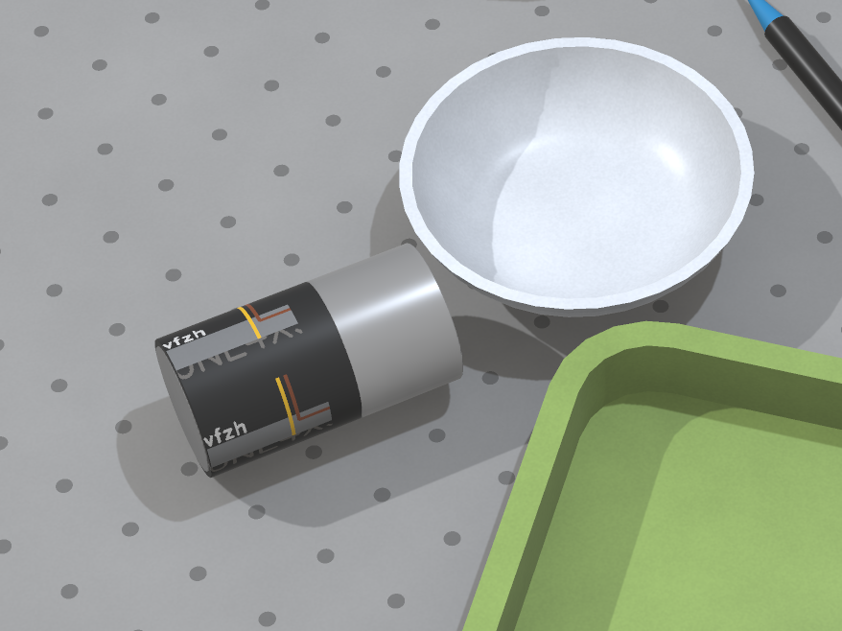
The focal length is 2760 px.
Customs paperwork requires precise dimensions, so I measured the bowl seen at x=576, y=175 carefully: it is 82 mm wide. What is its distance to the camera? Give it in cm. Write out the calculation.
Physical size ≈ 8.2 cm (your figure)
Endpoints: (400, 177), (753, 177)
Size in pixels = 753 - 400 = 353 px
Distance from the camera = focal length · physical size / size in pixels = 2760 · 8.2 / 353 = 64.1 cm
